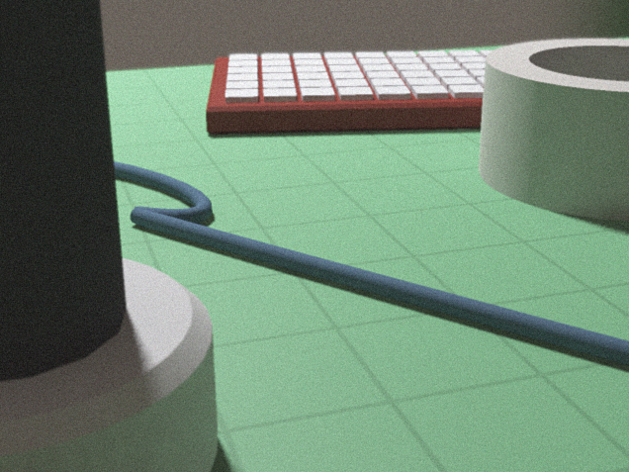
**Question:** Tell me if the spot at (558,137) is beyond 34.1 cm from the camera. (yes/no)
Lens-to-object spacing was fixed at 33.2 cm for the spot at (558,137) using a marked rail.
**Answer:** no

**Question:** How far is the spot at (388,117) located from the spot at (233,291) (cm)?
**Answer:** 18.9 cm

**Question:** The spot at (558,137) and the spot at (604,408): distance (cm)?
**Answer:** 13.8 cm

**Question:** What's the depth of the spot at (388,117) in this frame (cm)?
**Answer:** 44.2 cm

